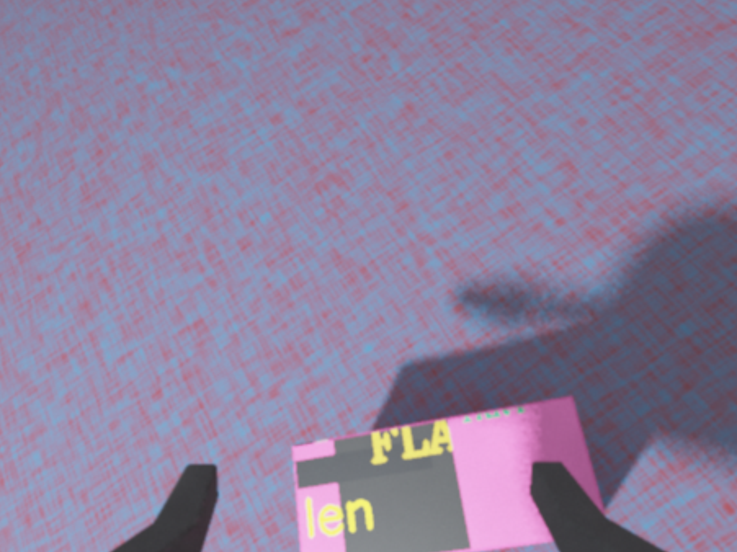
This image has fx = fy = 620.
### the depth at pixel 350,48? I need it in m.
0.399

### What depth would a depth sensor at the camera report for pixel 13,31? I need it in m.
0.496

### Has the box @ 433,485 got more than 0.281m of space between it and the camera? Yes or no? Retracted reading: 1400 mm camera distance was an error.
No

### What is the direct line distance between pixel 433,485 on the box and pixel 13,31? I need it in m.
0.504

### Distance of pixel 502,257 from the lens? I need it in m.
0.32

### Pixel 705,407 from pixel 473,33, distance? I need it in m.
0.245

